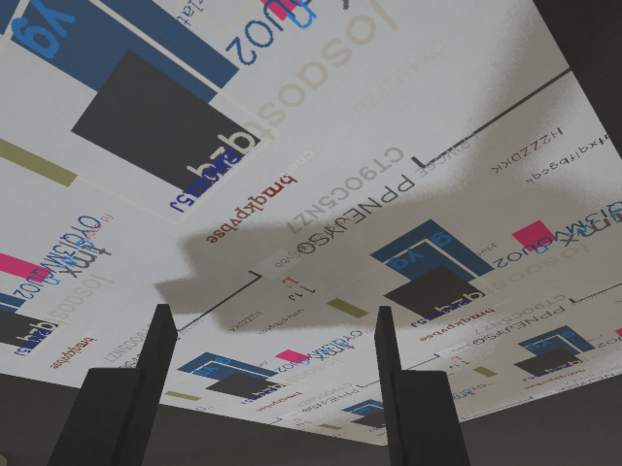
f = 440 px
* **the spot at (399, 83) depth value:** 0.086 m
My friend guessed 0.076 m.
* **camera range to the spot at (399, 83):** 0.086 m
